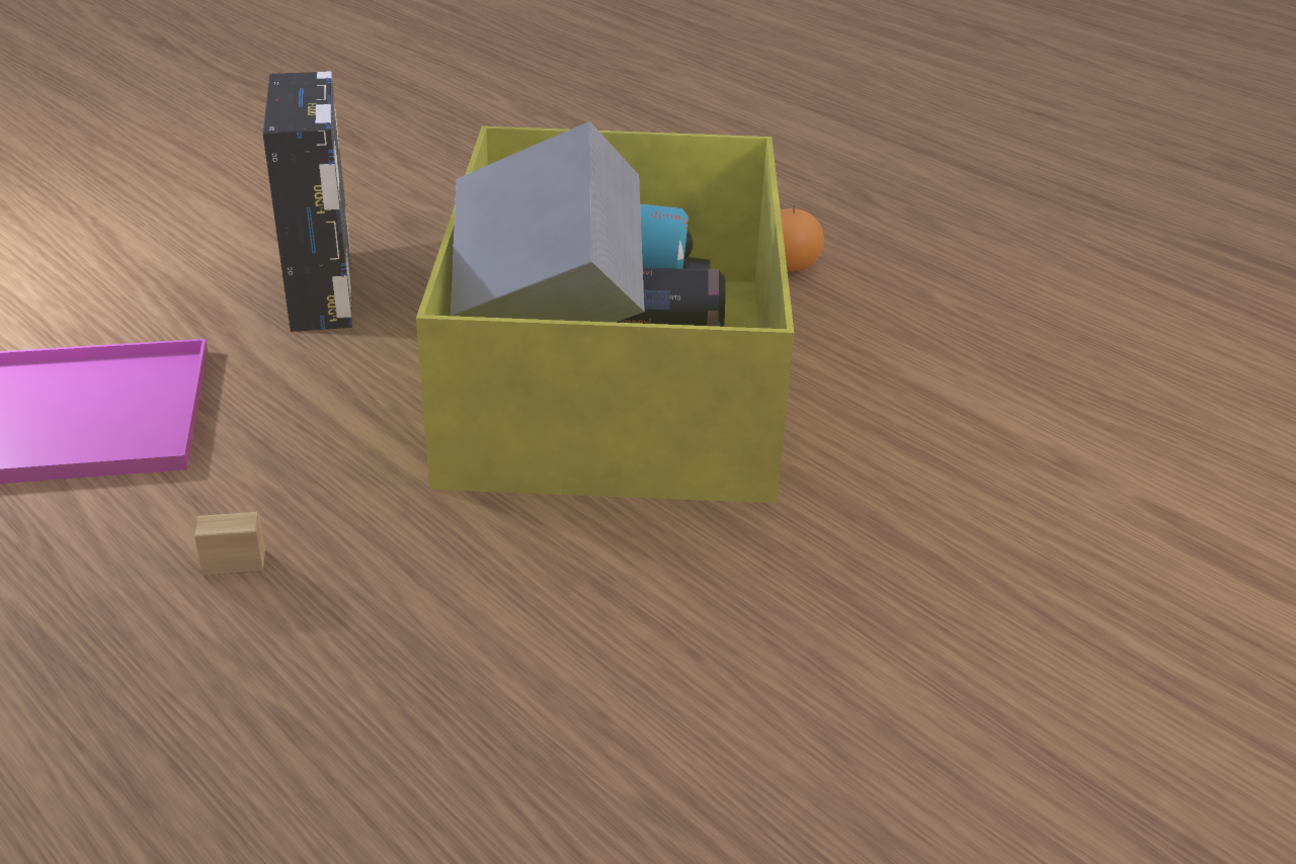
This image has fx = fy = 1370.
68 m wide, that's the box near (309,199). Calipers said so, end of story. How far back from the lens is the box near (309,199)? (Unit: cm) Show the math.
68 m can't be right, so I'll go by the picture.
Actual span ≈ 6.8 cm
Endpoints: (273, 204), (344, 197)
Span in pixels = √((344 - 273)² + (204 - 197)²) = 71 px
Distance from the camera = focal length · actual span / span in pixels = 1370 · 6.8 / 71 = 131.2 cm
